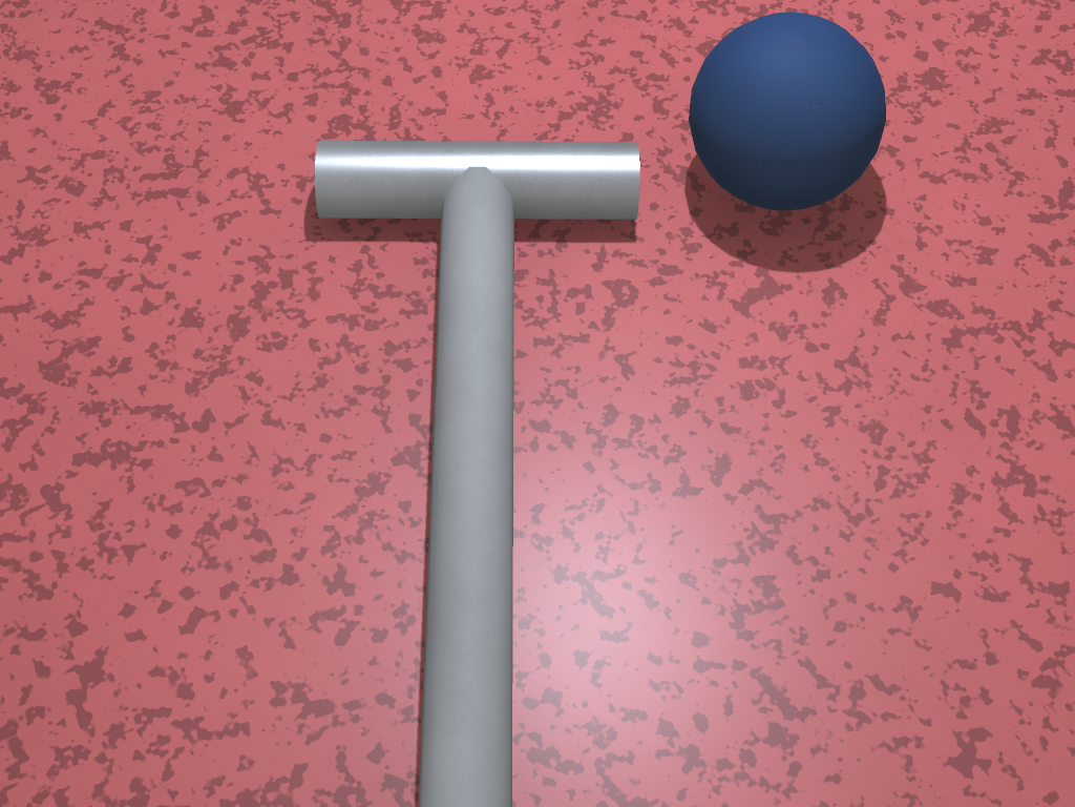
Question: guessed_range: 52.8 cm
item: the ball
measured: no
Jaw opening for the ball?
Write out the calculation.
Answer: Depth ≈ 55.1 cm
Edge pixels: (717, 182), (858, 41)
Size in the image = √((858 - 717)² + (182 - 41)²) = 199 px
Focal length ≈ 1650 px
True size = depth · size in the image / focal length = 55.1 · 199 / 1650 = 6.6 cm
